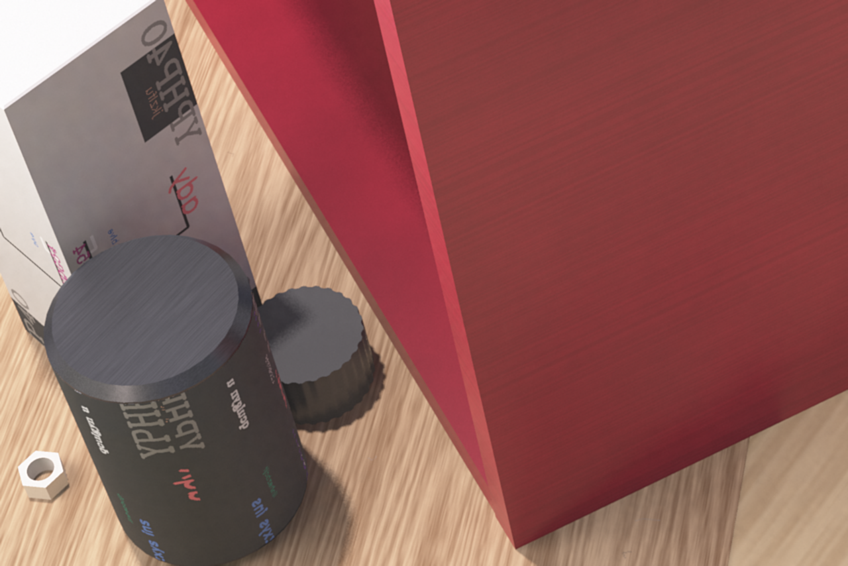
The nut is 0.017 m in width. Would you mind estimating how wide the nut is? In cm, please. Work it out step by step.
Real size = 1.7 cm (given)
So the width is 1.7 cm.
